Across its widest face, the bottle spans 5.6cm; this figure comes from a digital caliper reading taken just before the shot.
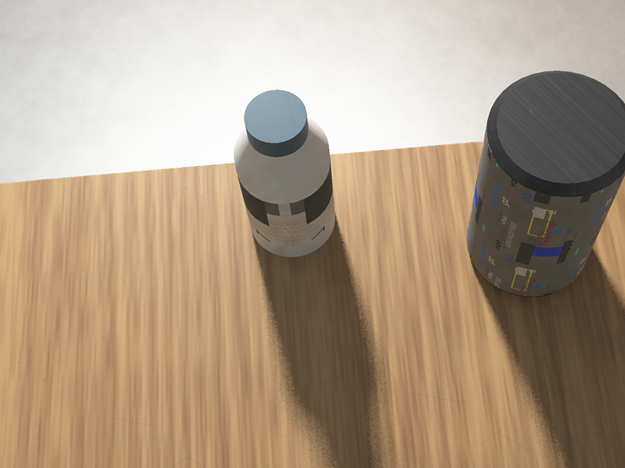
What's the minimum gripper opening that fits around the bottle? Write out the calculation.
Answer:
True size = 5.6 cm (as stated)
No estimate is needed, so the answer is 5.6 cm.
